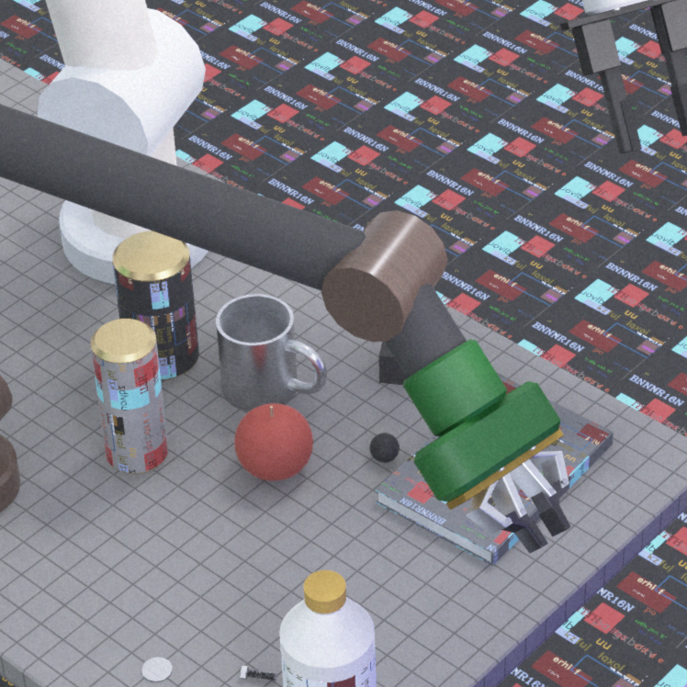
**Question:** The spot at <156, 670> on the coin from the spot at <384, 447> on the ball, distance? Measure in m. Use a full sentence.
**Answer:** In the real scene, the spot at <156, 670> on the coin and the spot at <384, 447> on the ball are separated by 0.28 m, point to point.

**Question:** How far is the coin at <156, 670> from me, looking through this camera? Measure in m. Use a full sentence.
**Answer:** The distance between the lens and the coin at <156, 670> is 1.8 m.

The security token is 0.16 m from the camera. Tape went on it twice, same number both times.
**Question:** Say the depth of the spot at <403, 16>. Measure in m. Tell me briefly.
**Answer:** The depth of the spot at <403, 16> is 3.57 m.

